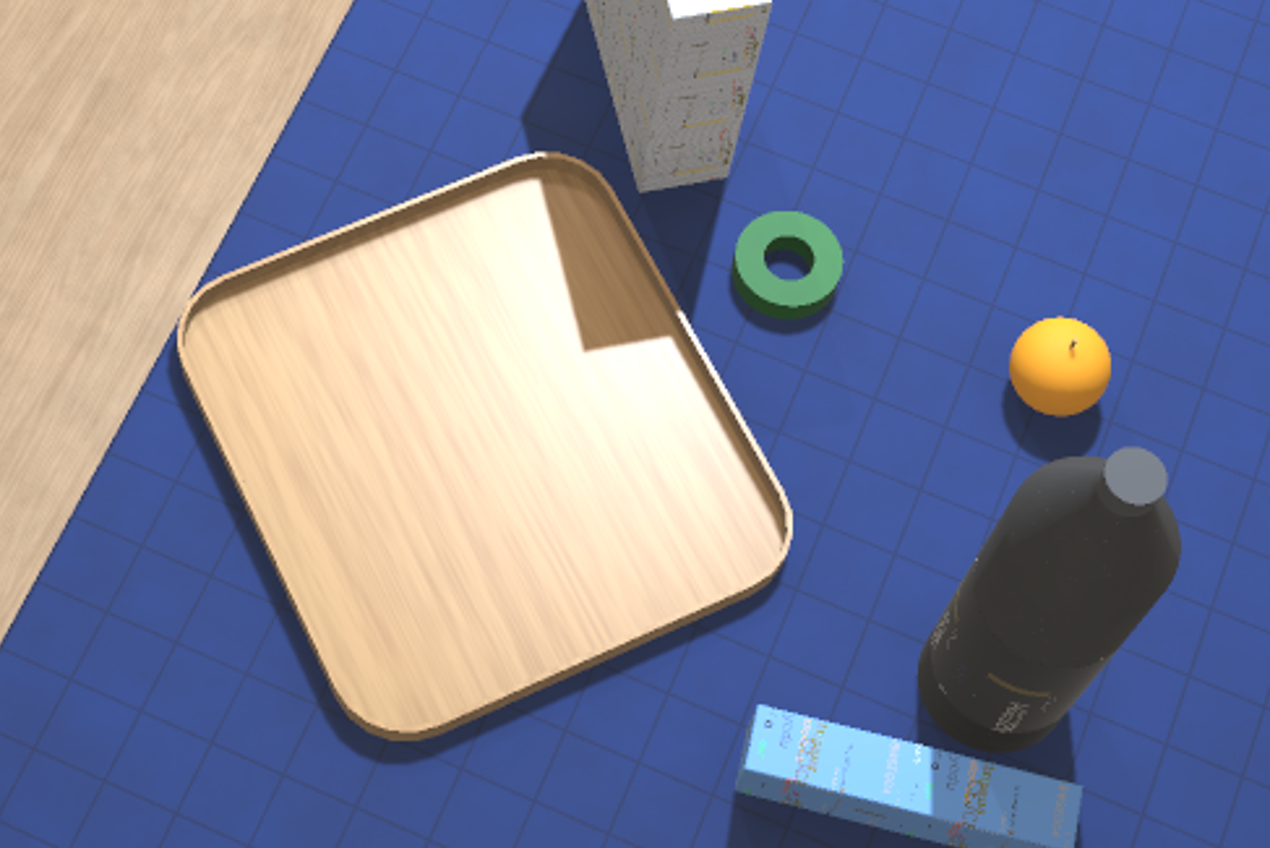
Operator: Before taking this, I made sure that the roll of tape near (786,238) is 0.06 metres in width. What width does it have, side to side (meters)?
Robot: 0.06 metres
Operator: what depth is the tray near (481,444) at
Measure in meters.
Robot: 1.39 metres
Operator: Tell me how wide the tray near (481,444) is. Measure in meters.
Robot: 0.27 metres
